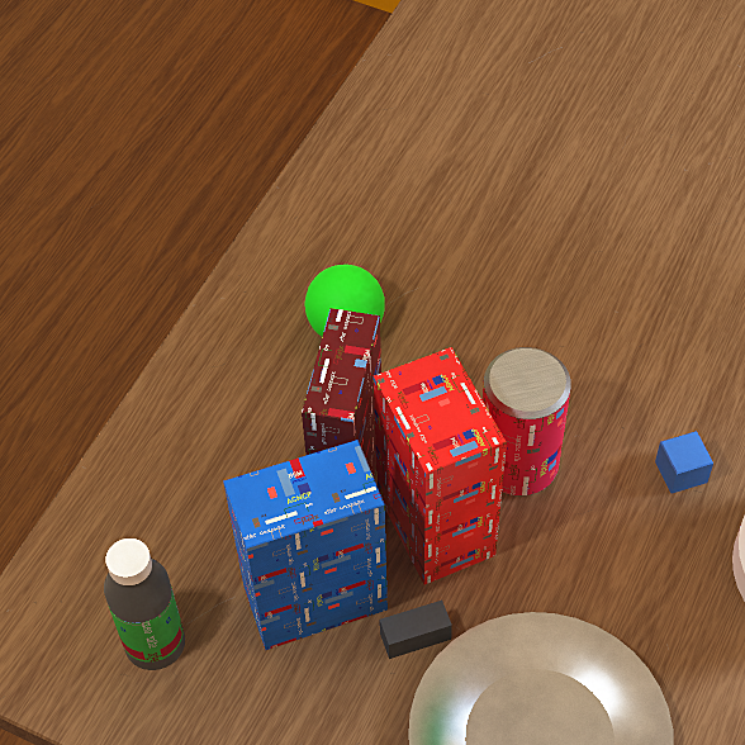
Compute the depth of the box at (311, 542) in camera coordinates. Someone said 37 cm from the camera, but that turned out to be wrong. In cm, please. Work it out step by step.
Physical span ≈ 10.4 cm
Edge pixels: (240, 566), (384, 522)
Span in pixels = √((384 - 240)² + (566 - 522)²) = 151 px
Focal length ≈ 1550 px
Distance = focal length · physical span / span in pixels = 1550 · 10.4 / 151 = 106.8 cm
